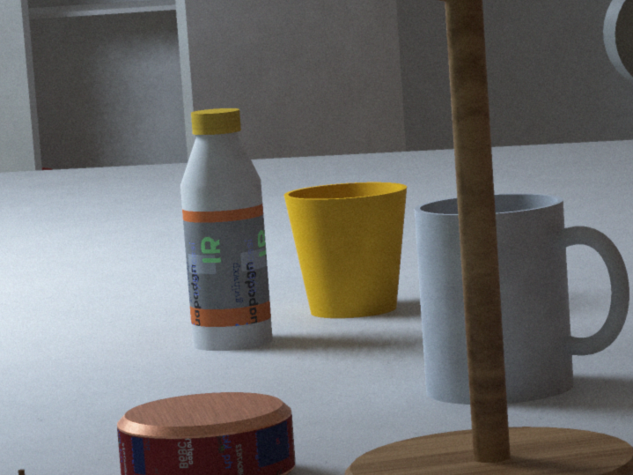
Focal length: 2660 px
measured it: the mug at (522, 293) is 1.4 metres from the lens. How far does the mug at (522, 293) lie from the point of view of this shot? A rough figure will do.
1.4 metres
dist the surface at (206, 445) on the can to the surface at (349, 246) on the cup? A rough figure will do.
0.5 metres
